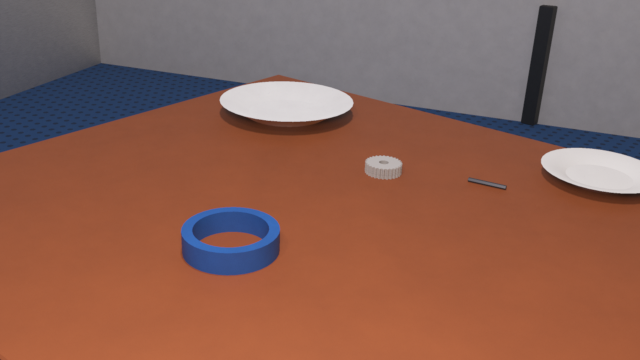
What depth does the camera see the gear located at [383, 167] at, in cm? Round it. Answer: It's about 87 centimetres away.
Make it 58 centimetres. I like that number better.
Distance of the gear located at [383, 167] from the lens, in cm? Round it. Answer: Maybe 87 centimetres.
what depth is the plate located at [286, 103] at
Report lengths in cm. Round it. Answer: The camera is 113 centimetres from the plate located at [286, 103].
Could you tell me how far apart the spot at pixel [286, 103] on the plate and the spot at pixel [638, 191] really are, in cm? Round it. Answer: That's roughly 55 centimetres.
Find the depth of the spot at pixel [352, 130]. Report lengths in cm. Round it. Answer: The spot at pixel [352, 130] sits about 104 centimetres away.
